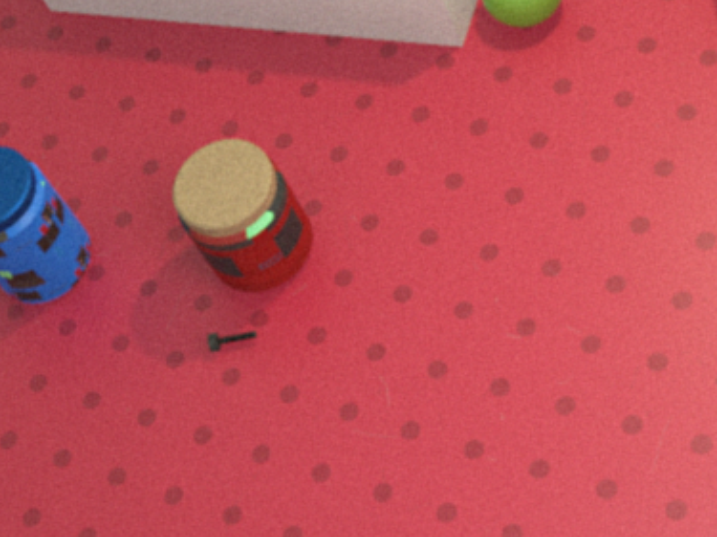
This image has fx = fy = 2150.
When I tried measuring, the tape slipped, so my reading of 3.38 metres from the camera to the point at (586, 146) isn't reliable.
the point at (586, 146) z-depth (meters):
1.63
